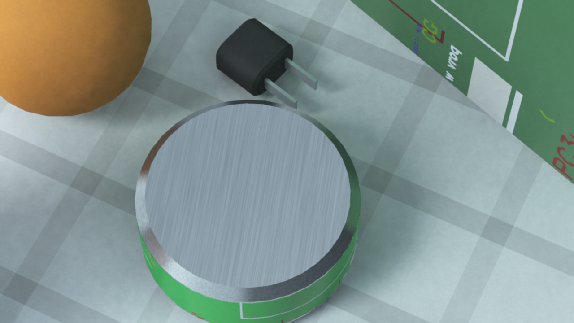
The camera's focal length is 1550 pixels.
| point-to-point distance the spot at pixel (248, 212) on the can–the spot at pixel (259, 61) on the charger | 7.8 cm |
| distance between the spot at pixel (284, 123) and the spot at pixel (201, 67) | 6.7 cm |
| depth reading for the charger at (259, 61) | 62.6 cm |
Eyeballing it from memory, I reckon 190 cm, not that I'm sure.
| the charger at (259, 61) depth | 62.6 cm |
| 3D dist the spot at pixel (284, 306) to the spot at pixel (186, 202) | 5.3 cm |
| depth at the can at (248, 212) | 57.5 cm |
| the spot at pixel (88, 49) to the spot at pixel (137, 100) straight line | 5.8 cm |
